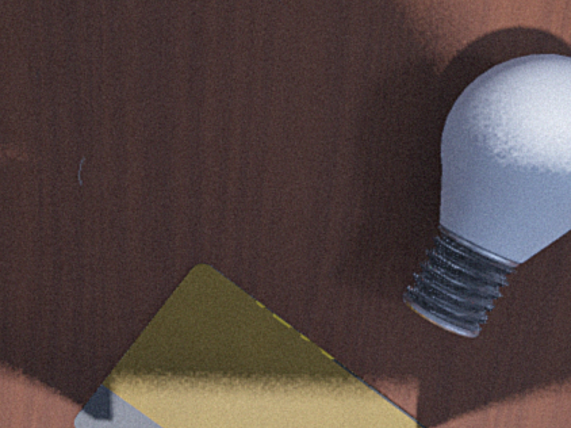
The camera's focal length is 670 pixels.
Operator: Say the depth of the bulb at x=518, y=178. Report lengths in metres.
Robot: The bulb at x=518, y=178 is at a depth of 0.117m.
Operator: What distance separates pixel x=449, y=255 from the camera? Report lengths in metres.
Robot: The distance from the camera to pixel x=449, y=255 is 0.133m.
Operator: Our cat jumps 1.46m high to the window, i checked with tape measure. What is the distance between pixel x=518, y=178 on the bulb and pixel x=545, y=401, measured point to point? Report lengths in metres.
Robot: Between pixel x=518, y=178 on the bulb and pixel x=545, y=401, the distance is 0.068m.
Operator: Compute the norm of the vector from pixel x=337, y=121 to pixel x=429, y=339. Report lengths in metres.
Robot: Measured point to point, pixel x=337, y=121 and pixel x=429, y=339 are 0.054m apart.
